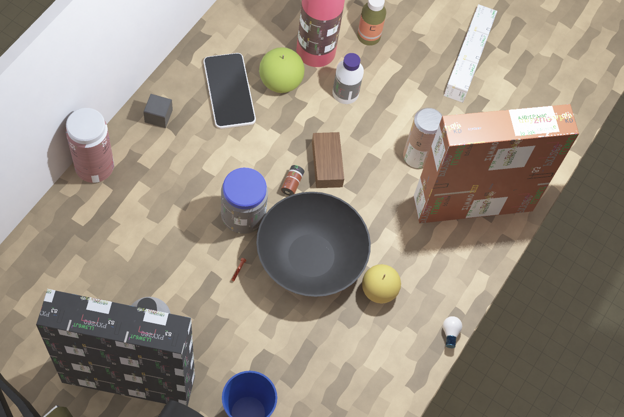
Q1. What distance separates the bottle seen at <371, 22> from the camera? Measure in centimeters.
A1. Estimated at 203 cm.

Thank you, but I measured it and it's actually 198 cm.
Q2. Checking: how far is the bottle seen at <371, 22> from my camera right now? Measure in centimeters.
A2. The stated value is 198 cm.

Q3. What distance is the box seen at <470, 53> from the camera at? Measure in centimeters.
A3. That's 200 cm.

